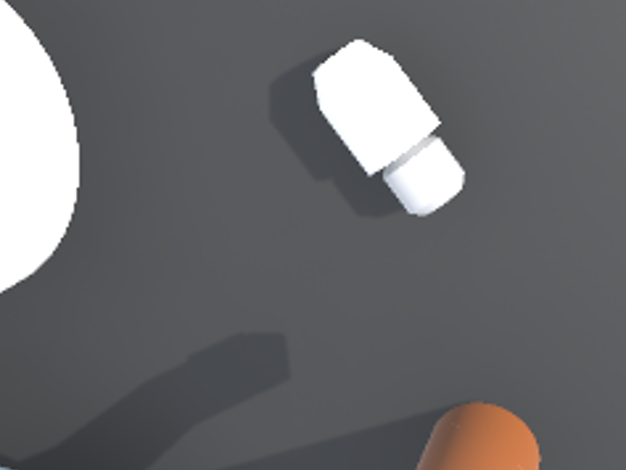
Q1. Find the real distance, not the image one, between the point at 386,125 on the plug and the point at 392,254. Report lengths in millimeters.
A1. About 41 millimeters

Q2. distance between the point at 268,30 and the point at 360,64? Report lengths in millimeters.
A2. About 32 millimeters

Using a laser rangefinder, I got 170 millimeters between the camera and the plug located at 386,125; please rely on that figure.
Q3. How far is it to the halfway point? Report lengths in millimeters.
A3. 85 millimeters

